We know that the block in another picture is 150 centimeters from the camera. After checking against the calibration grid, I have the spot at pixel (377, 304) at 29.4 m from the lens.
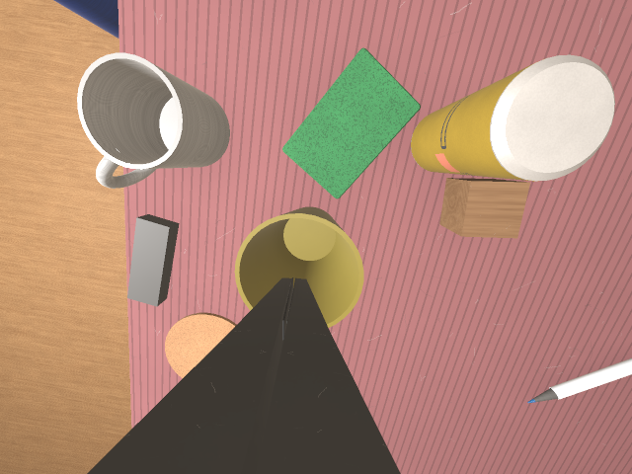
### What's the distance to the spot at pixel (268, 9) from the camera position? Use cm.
22.5 centimeters

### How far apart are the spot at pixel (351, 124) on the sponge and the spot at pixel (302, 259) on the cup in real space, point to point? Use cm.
13.6 centimeters

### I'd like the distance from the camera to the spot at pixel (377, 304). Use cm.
It looks closer to 29.4 centimeters, so I'd double-check that 29.4 m.

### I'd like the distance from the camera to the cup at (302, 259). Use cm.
27.9 centimeters

